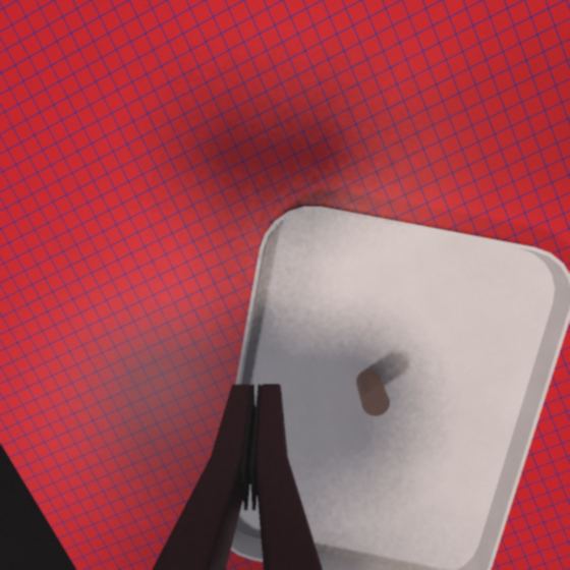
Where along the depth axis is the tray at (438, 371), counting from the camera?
About 27.6 cm from the camera.
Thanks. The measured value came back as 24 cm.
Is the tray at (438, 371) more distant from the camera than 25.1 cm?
No.
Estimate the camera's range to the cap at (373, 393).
The camera is 21.6 cm from the cap at (373, 393).
